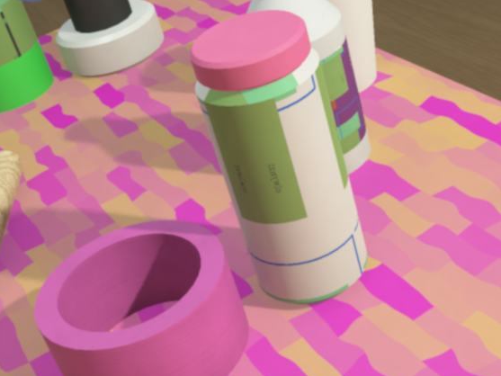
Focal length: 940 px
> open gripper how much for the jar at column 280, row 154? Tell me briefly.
Around 59 mm, I'd say.
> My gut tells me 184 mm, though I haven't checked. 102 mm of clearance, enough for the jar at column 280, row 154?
yes
